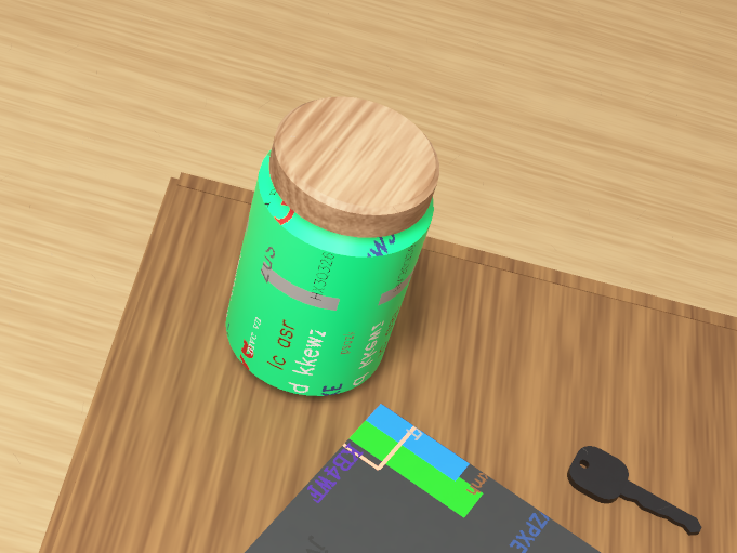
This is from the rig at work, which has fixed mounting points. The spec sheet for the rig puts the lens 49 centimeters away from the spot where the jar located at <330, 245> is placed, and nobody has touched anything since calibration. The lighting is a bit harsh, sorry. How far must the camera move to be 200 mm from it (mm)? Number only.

290

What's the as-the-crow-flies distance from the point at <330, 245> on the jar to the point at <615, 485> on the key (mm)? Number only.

156

